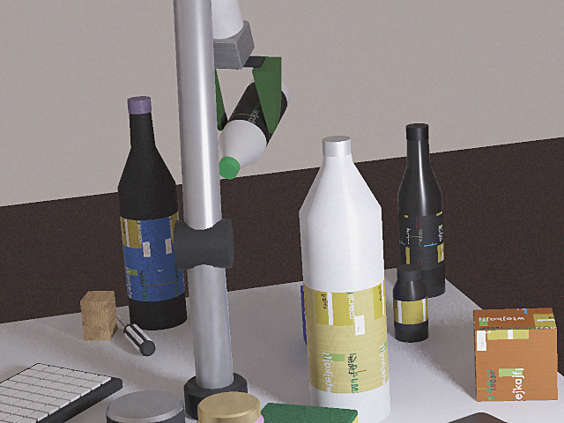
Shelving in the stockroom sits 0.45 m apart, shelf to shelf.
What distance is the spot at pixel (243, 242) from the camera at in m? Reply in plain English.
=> Roughly 5.37 m.
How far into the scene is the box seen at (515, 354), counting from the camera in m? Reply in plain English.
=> 1.64 m or so.
